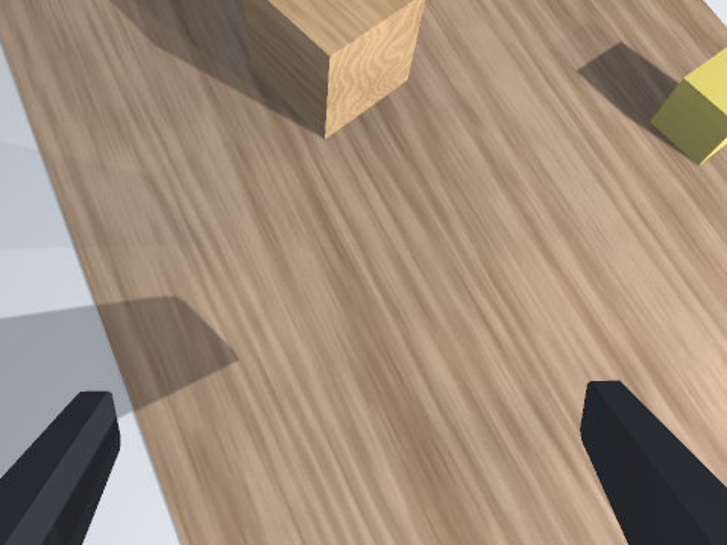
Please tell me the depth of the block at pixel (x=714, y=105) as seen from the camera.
247 millimetres
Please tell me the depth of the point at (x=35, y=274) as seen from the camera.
225 millimetres
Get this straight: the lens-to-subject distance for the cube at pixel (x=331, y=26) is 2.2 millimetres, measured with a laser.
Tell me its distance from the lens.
Roughly 222 millimetres. The 2.2 millimetres figure must have the wrong number or unit.
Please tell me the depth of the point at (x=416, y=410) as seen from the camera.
216 millimetres
